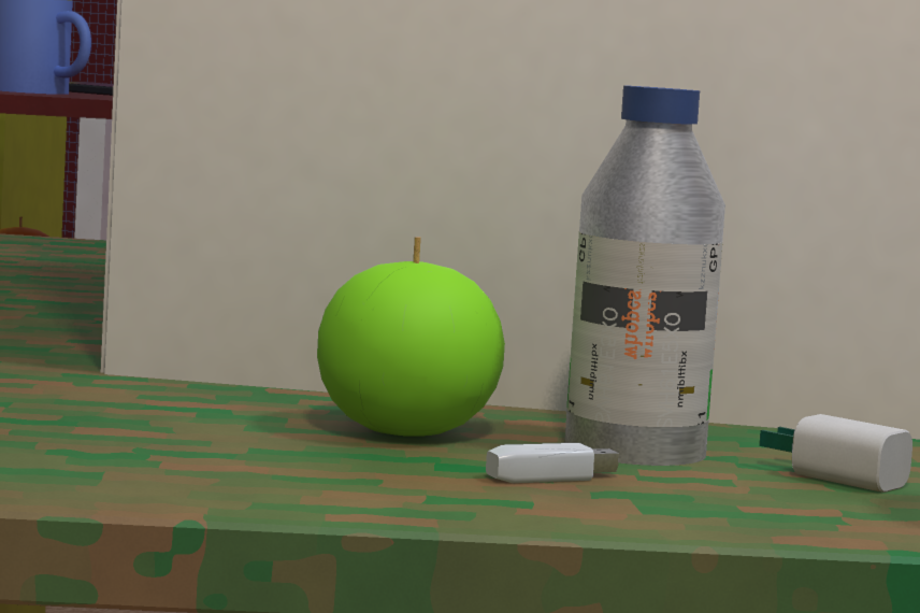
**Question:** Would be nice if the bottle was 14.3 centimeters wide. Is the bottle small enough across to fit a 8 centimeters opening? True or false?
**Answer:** true

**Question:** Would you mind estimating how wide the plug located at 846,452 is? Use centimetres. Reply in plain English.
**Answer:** Somewhere near 2.3 centimeters.

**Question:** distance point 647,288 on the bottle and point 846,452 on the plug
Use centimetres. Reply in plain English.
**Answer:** Roughly 9.7 centimeters.

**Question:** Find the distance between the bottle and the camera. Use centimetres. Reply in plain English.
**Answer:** About 77.3 centimeters.

